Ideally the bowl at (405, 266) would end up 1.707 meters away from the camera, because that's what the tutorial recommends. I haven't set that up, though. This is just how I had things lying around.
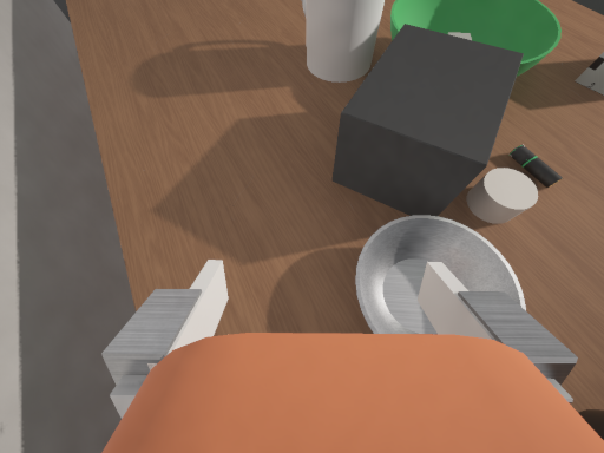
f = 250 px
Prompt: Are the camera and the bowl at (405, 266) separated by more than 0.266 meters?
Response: Nope.

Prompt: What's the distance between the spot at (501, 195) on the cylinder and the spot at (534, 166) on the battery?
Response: 0.076 meters.

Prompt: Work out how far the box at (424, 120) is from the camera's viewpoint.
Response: 0.18 meters.

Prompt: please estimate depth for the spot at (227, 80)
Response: 0.343 meters.

